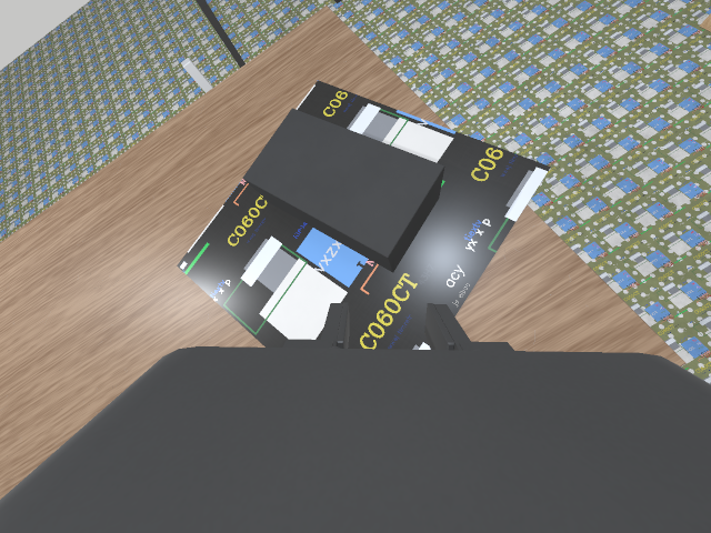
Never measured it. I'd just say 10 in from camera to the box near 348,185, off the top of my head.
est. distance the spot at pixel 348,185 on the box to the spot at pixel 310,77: 13 in
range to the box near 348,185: 13 in
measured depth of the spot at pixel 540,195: 47 in
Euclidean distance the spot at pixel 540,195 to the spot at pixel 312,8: 84 in
